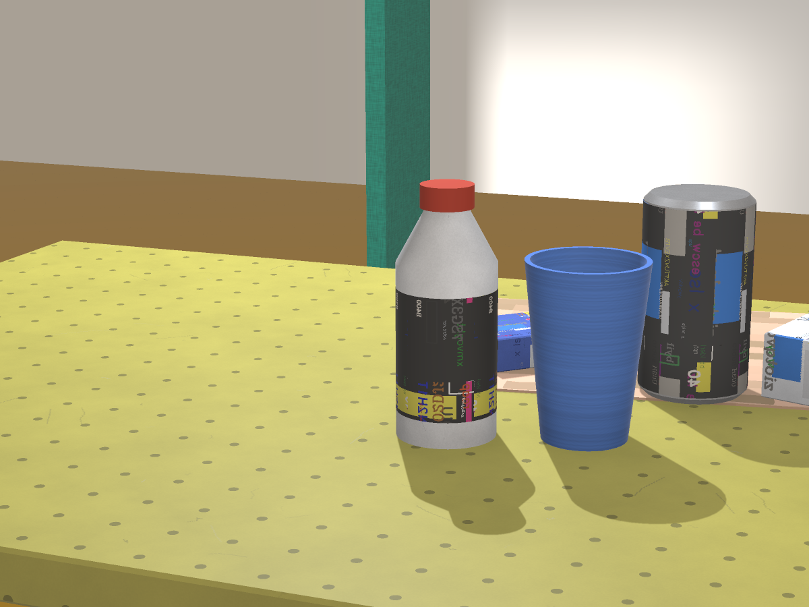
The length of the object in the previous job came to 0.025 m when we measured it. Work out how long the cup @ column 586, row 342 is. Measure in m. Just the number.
0.117
